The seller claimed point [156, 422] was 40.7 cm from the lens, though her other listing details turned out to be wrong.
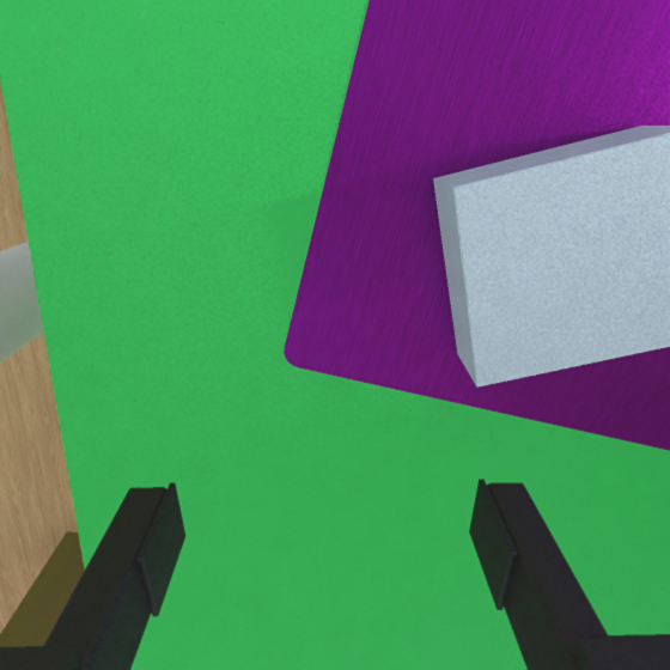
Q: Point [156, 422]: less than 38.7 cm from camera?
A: yes
